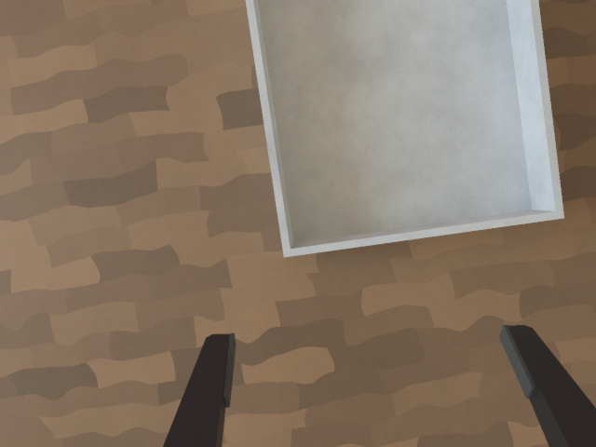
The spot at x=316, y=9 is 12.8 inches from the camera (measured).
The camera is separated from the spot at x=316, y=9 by 12.8 inches.
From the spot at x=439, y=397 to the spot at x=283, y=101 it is 8.9 inches.
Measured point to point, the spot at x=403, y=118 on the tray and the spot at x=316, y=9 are 3.6 inches apart.
